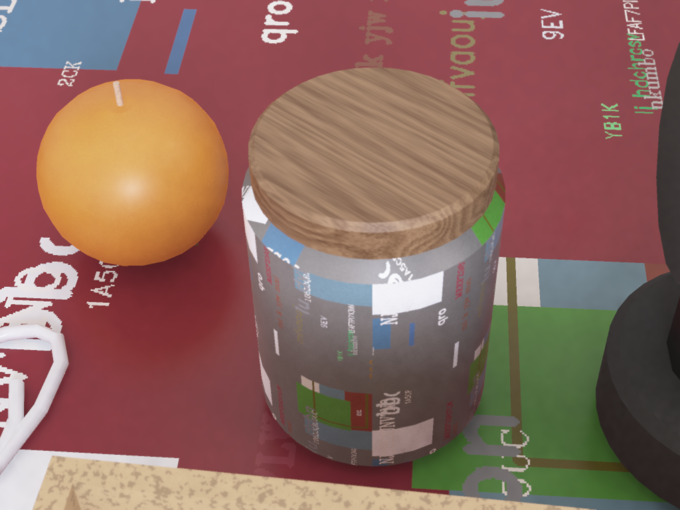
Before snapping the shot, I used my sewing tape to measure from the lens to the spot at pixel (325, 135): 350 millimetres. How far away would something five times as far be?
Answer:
1750 millimetres
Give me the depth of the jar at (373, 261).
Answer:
about 334 millimetres
